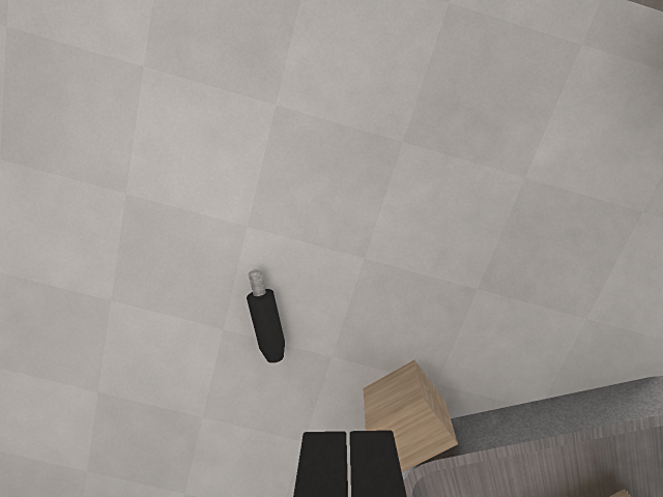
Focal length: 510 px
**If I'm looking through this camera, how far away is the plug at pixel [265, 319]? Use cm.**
Approximately 21.3 cm

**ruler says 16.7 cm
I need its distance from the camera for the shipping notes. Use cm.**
16.7 cm

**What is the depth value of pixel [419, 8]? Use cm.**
Approximately 14.1 cm

